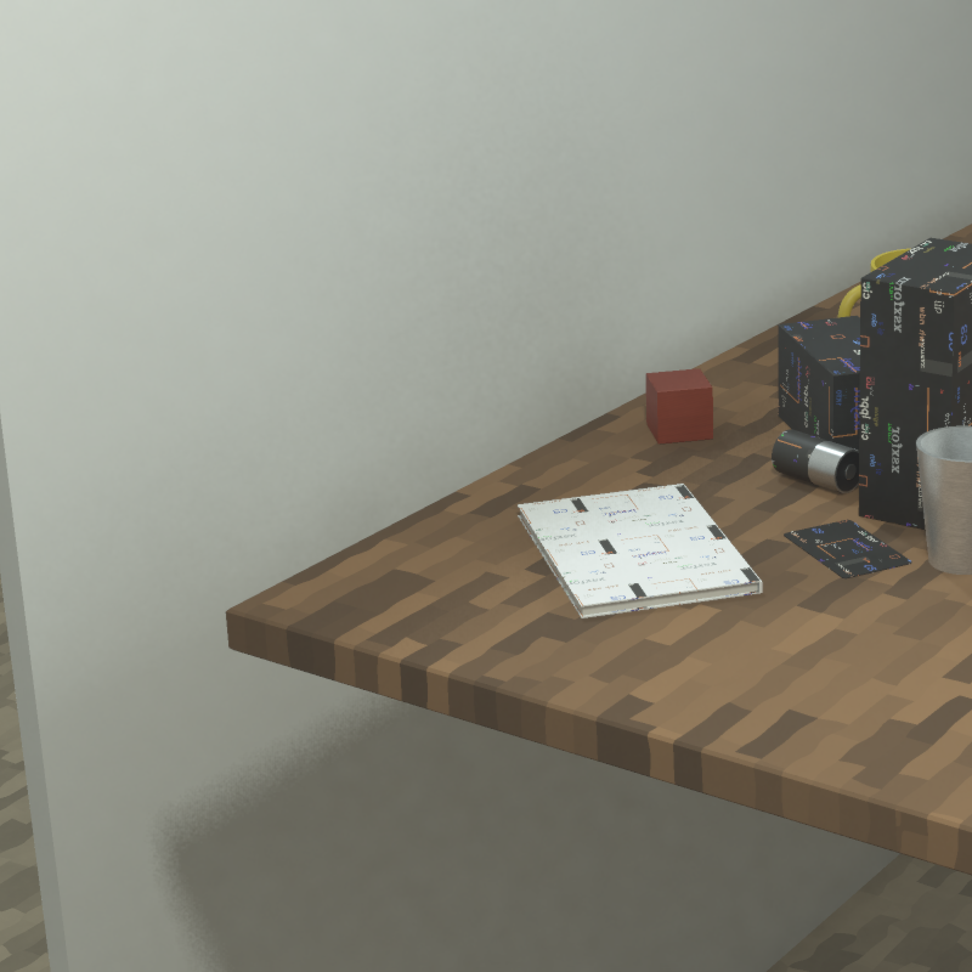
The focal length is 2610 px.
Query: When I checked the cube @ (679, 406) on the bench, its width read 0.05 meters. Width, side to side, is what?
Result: 0.05 meters
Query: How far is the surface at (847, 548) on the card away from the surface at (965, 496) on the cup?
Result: About 0.11 meters
